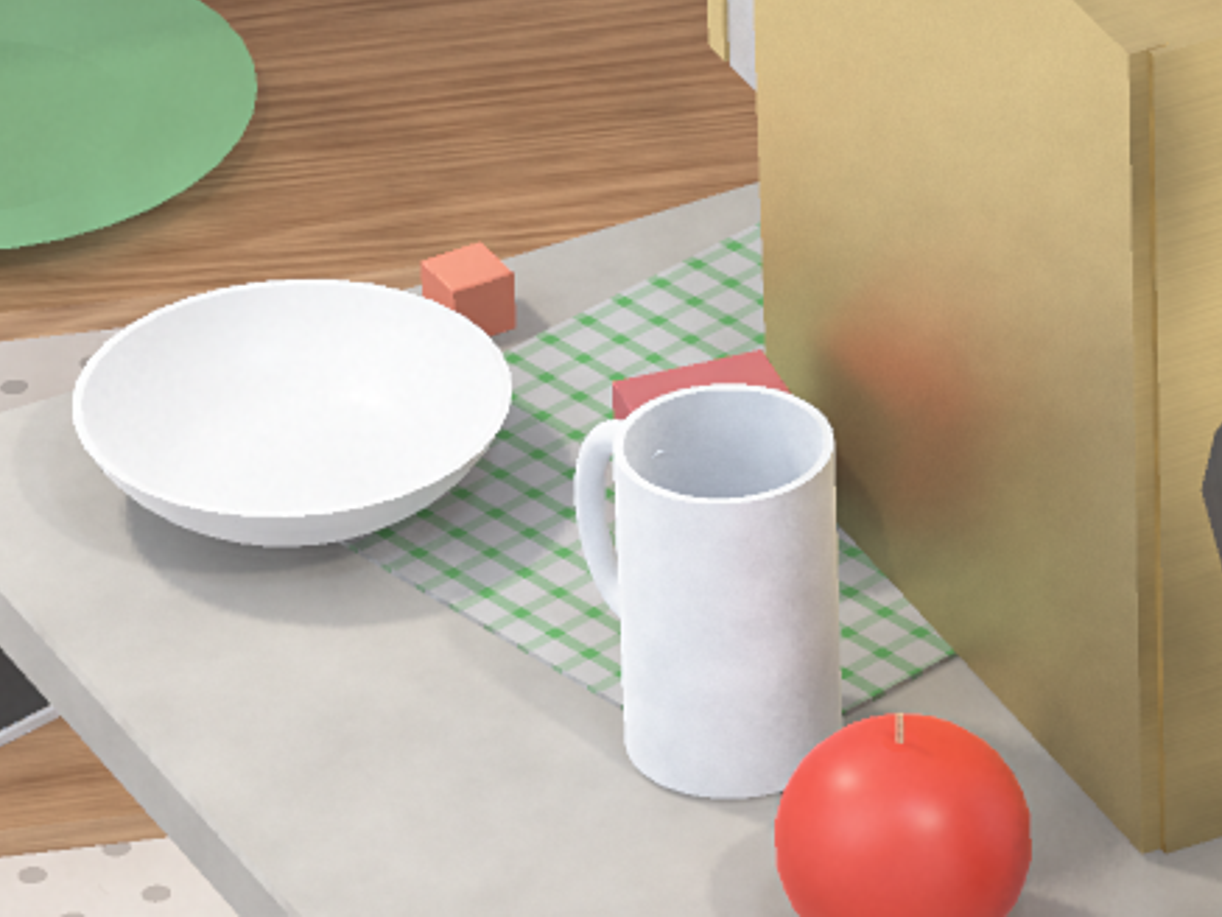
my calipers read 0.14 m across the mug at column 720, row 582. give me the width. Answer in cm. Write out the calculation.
Actual size ≈ 14.0 cm, as given
No estimate is needed, so the answer is 14.0 cm.
